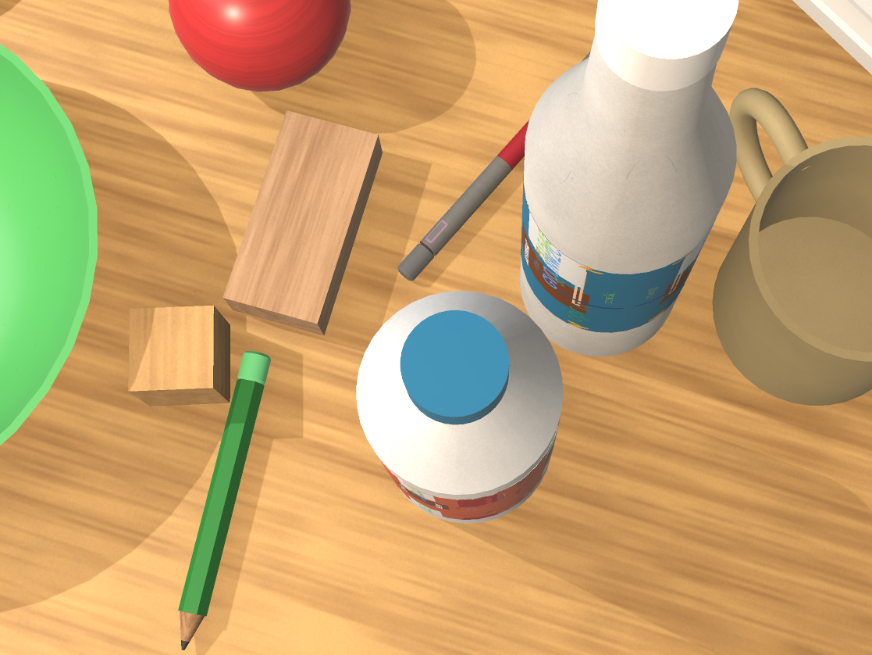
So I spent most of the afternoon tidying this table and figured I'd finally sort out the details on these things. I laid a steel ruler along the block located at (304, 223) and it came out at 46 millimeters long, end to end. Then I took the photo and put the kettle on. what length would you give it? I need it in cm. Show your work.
Physical span ≈ 4.6 cm (as stated)
So the length is 4.6 cm.
